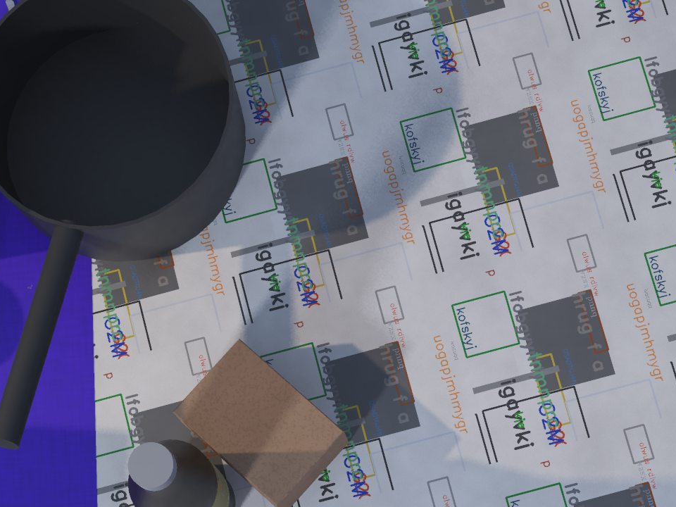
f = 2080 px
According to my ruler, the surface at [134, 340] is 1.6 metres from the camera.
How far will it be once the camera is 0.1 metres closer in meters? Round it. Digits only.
1.5

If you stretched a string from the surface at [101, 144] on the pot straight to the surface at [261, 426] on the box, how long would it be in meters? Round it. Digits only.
0.3

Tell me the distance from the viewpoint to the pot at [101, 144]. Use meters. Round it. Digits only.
1.6

